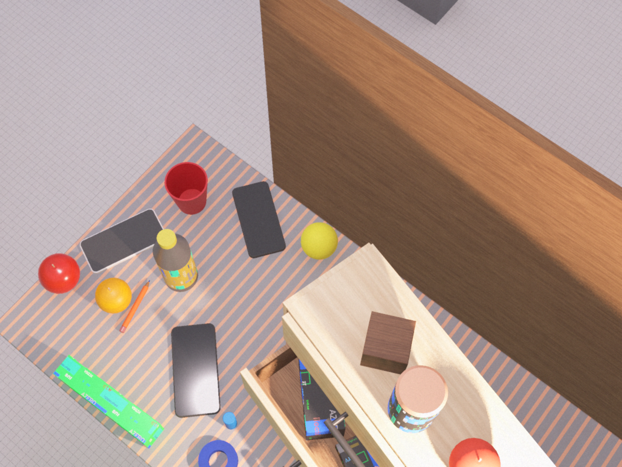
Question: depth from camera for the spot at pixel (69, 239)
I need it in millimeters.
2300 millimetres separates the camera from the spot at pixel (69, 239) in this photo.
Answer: 2300 millimetres

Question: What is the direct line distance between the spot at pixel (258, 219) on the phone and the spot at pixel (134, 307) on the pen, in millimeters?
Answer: 271 millimetres

